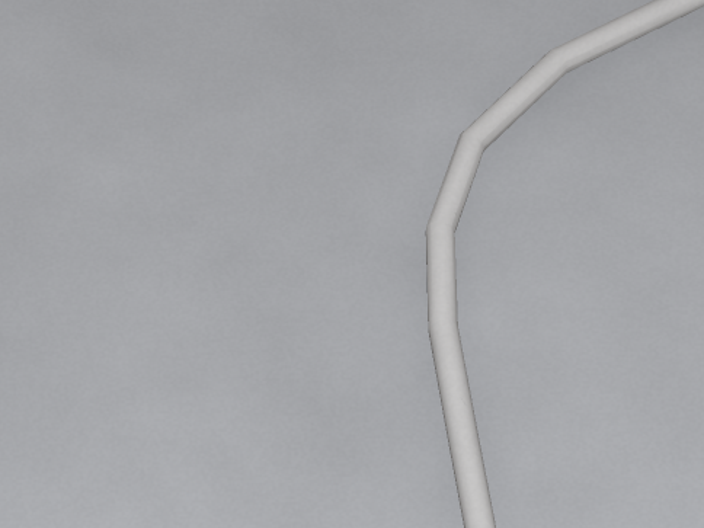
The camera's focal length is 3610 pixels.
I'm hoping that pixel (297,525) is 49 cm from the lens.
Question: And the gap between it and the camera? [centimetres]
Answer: Its depth is about 61.6 centimetres.

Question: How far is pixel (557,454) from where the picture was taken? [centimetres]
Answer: Approximately 62.3 centimetres.

